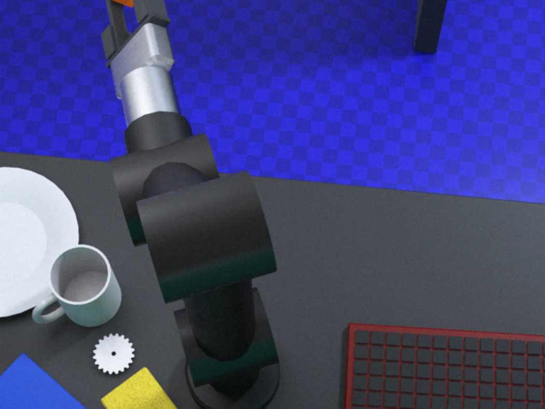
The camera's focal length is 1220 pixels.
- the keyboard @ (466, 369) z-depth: 1.47 m
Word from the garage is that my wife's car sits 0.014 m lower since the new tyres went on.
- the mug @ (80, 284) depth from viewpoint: 1.532 m
